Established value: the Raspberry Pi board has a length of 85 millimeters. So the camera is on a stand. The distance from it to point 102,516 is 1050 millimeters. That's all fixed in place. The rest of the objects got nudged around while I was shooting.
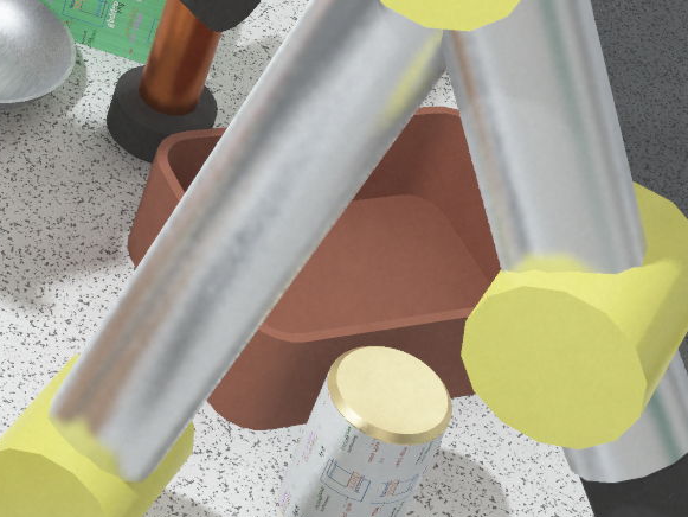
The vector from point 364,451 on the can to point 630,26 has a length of 1943 millimeters.
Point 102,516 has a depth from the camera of 1050 millimeters.
